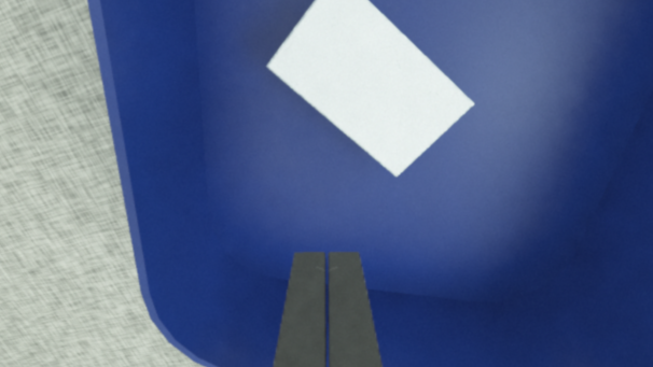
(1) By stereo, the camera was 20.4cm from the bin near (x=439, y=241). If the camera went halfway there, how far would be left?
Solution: 10.2cm.
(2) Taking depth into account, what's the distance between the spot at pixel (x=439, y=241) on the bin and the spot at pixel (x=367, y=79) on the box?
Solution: Roughly 10.7cm.
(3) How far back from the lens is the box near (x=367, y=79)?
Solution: Roughly 14.4cm.
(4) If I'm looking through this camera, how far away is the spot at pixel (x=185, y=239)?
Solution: Roughly 17.7cm.
